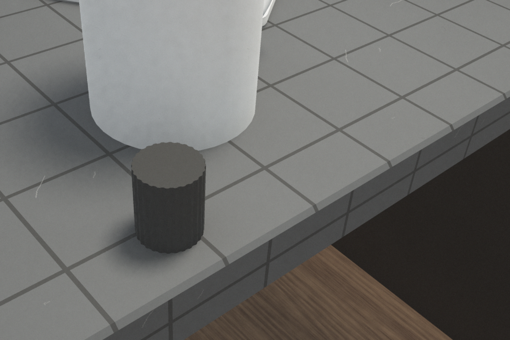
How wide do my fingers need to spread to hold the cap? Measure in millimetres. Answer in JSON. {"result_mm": 24}
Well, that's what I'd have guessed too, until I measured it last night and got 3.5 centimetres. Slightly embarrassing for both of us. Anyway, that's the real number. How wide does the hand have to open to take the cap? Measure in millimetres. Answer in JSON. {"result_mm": 35}
